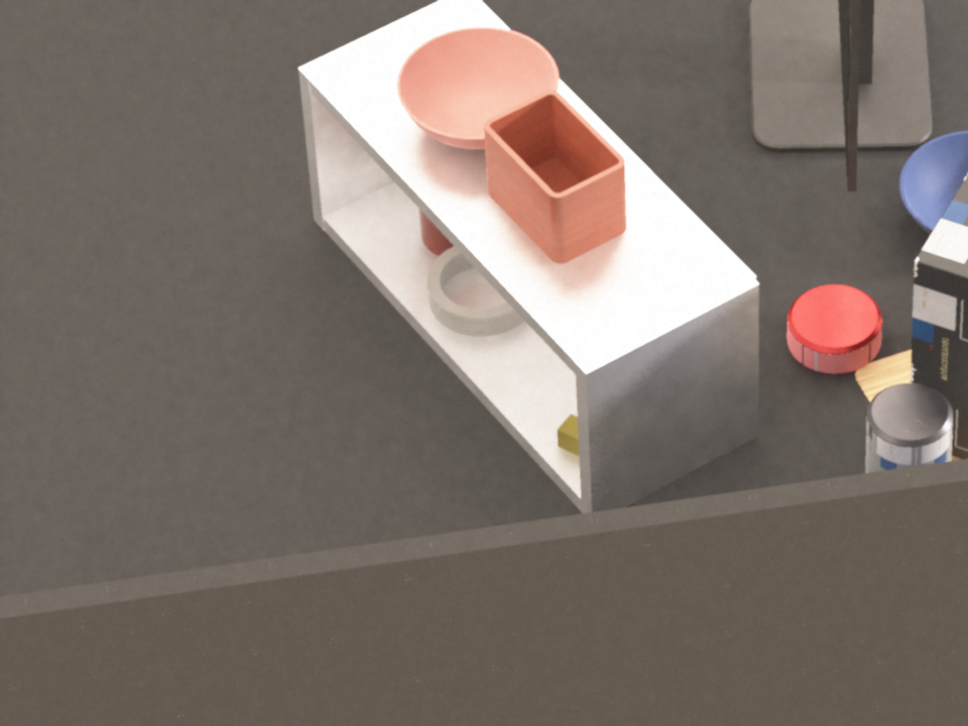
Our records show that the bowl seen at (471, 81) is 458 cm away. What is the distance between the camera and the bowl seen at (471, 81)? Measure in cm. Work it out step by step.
Depth = 458.0 cm (from the question)
There's nothing to calculate: the depth is 458.0 cm.
